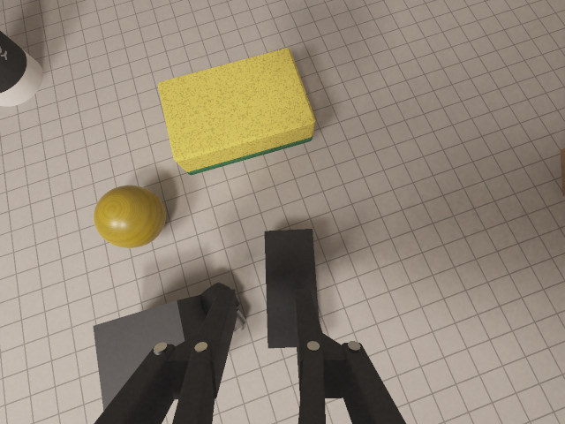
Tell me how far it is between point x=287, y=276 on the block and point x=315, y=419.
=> 10.3 centimetres
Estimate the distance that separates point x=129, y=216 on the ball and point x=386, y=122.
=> 20.1 centimetres
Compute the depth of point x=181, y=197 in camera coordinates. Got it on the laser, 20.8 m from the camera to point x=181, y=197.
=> About 20.8 centimetres, going by the photo. Is 20.8 m a typo?
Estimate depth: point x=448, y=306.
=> 18.5 centimetres
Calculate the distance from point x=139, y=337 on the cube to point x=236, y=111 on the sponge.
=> 15.2 centimetres
